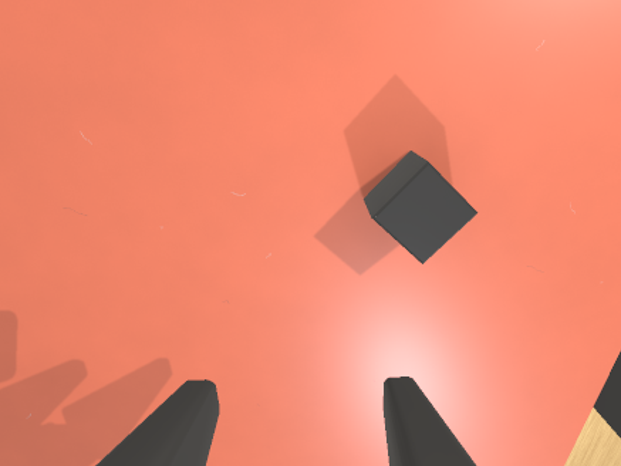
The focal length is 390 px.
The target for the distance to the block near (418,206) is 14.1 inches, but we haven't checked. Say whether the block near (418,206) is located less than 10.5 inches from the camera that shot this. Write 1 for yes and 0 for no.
1
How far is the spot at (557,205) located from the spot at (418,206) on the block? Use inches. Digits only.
3.7
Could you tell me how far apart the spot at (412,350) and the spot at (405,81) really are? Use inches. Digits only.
6.2
